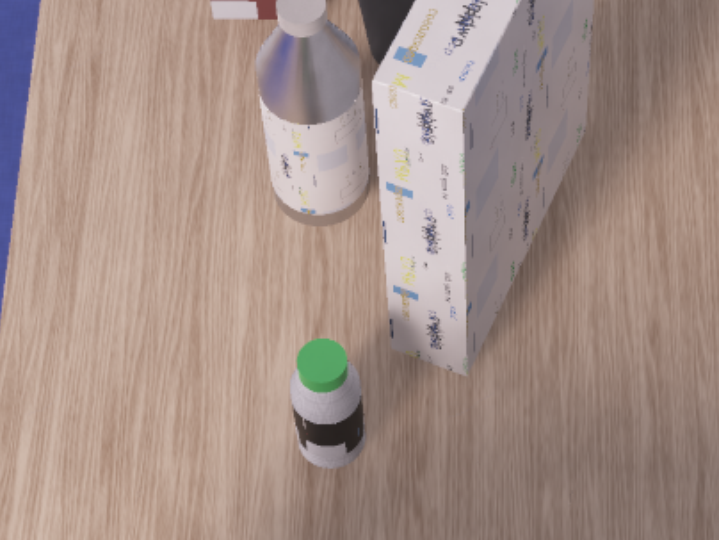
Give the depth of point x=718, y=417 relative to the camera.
1.48 m

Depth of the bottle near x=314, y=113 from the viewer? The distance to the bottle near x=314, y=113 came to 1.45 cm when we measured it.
Roughly 1.45 m. The 1.45 cm figure must have the wrong number or unit.

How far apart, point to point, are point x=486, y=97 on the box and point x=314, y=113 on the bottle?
0.19 m

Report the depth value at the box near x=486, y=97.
1.28 m

